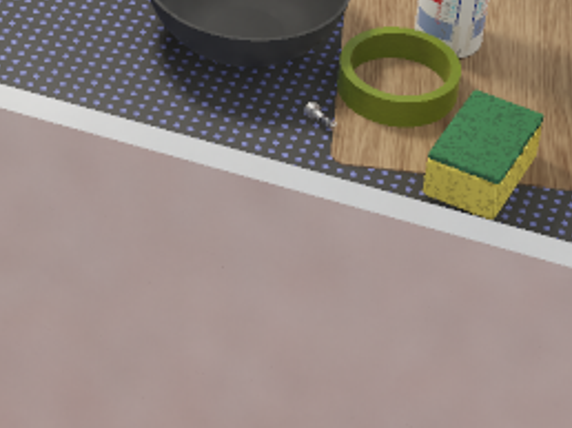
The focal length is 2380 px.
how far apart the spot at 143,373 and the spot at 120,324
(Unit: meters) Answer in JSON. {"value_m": 0.04}
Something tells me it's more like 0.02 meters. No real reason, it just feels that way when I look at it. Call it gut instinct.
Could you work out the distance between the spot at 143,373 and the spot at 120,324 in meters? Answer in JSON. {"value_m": 0.04}
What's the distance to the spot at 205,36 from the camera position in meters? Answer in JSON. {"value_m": 1.74}
